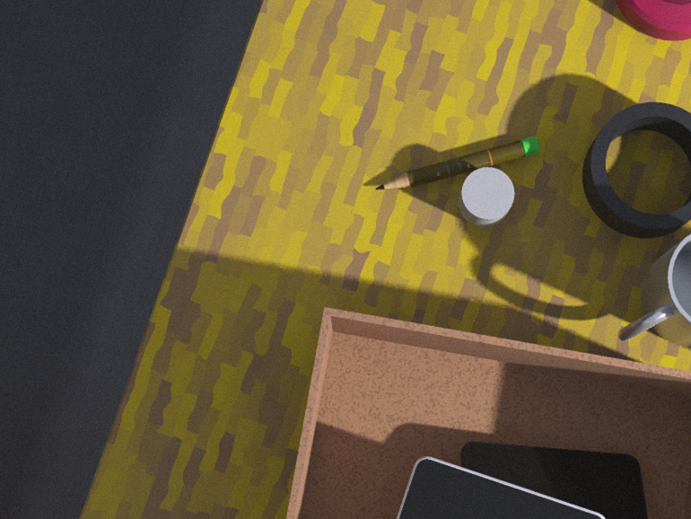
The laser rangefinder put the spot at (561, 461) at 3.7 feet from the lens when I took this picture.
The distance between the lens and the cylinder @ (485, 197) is 3.7 feet.
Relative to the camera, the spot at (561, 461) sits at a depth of 3.7 feet.
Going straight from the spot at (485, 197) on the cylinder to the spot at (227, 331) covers 0.7 feet.
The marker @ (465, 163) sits 3.8 feet from the camera.
